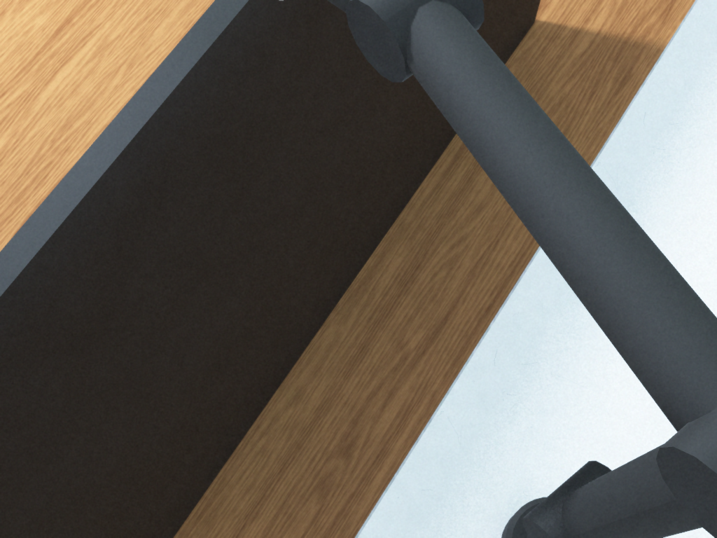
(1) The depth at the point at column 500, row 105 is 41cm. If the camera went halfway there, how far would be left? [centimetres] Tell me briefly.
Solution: That would be 20.5 cm.
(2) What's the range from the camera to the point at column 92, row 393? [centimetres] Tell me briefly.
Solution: 71.3 cm from the camera.
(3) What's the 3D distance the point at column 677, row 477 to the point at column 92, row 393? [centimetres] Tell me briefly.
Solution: 48 cm
